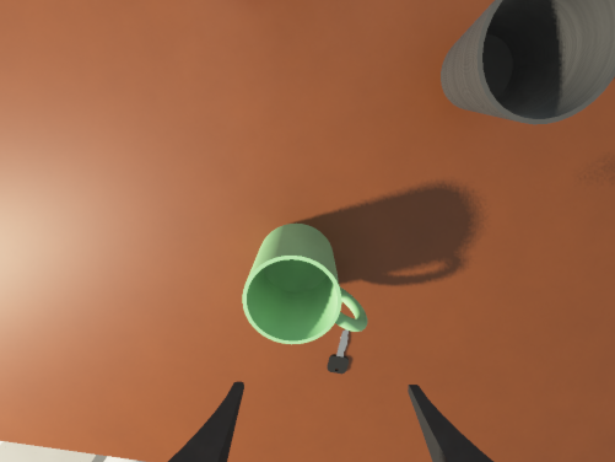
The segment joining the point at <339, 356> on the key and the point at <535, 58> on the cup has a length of 311 millimeters.
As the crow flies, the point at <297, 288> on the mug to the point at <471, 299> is 175 millimeters.
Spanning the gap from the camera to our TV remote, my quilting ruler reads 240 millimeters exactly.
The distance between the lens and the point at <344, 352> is 351 millimeters.
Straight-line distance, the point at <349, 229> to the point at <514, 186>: 153 millimeters.
